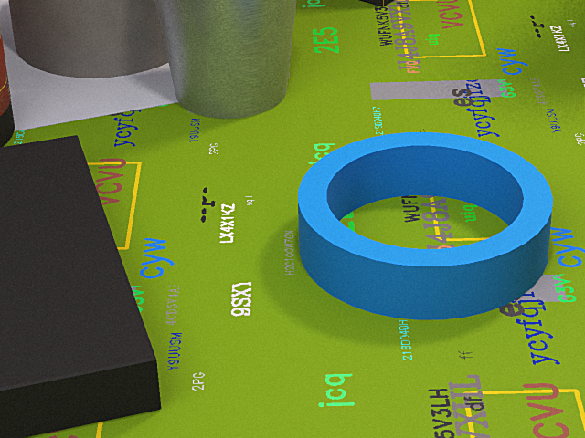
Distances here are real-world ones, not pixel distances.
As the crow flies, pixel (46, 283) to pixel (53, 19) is 20.9 cm.
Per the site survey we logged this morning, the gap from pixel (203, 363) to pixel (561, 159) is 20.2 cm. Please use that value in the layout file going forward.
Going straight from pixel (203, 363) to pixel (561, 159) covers 20.2 cm.
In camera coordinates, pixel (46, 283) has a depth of 52.4 cm.
